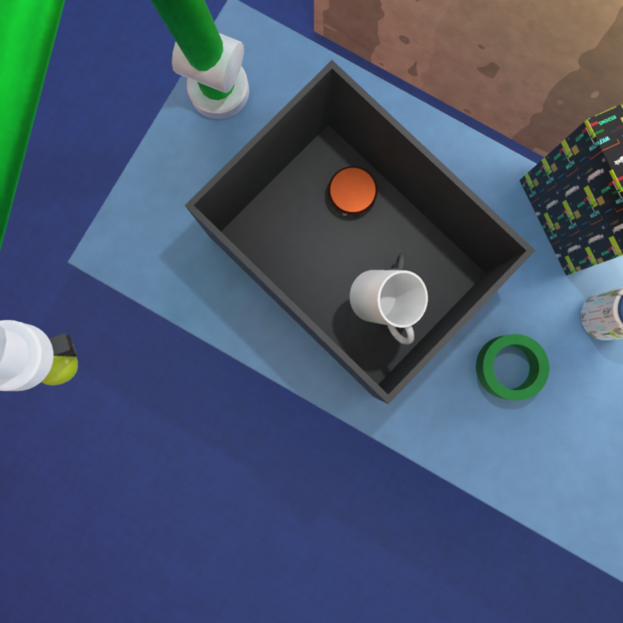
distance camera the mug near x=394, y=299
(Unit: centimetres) 100.7cm
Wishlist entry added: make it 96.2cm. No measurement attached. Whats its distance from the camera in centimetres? 100.7cm
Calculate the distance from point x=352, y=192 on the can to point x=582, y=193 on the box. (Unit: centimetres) 36.4cm
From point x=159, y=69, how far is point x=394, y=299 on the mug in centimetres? 121.6cm
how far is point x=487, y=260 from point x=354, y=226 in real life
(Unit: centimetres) 23.5cm
